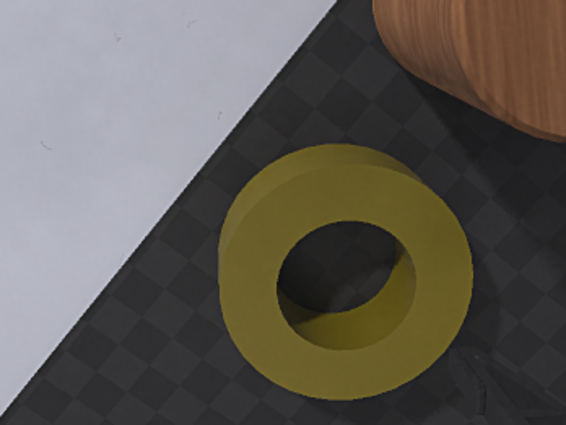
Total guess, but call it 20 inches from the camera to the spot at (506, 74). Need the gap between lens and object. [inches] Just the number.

4.6

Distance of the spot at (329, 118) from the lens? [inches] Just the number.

7

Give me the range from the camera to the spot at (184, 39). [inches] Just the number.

6.7

